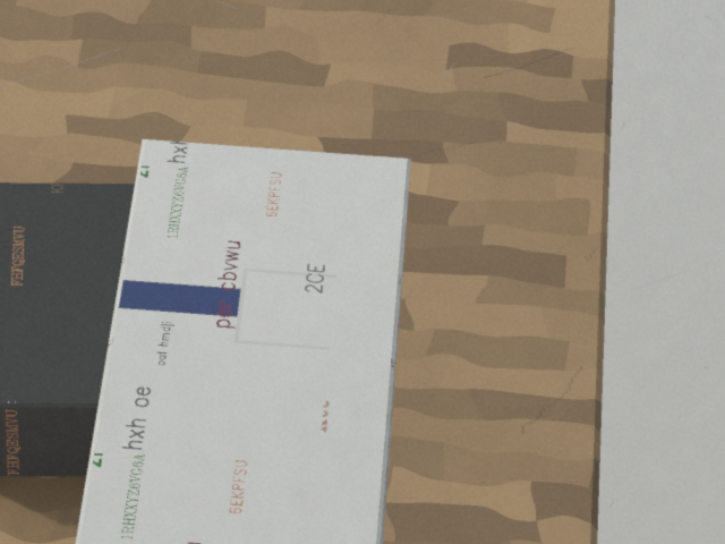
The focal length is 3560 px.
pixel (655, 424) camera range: 212 cm
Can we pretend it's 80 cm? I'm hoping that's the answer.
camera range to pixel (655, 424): 212 cm
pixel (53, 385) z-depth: 93 cm
